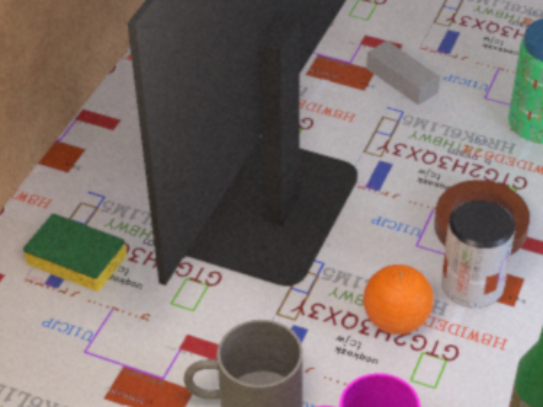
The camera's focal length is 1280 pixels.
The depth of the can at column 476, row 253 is 1.39 m.
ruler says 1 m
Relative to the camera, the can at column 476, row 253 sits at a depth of 1 m.
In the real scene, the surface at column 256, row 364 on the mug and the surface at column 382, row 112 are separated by 0.33 m, point to point.
